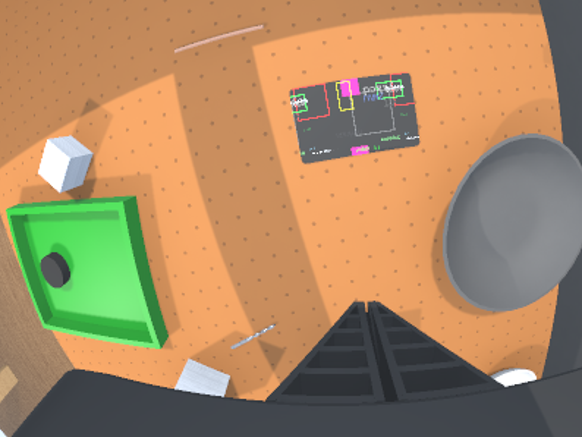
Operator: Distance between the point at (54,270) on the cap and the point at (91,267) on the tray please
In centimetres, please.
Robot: 4.5 centimeters
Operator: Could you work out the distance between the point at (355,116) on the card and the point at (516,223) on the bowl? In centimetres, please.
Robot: 16.1 centimeters
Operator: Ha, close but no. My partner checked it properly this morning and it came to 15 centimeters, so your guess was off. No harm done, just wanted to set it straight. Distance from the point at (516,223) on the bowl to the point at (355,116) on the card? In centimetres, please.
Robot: 15 centimeters
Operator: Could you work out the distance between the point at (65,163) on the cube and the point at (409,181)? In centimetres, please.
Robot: 24.7 centimeters
